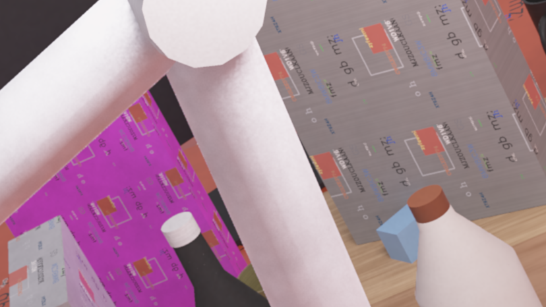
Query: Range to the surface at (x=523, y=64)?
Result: 1.8 m from the camera.
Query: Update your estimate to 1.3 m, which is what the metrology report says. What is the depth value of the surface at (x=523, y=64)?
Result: That's 1.3 m.
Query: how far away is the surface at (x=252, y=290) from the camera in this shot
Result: 1.3 m from the camera.
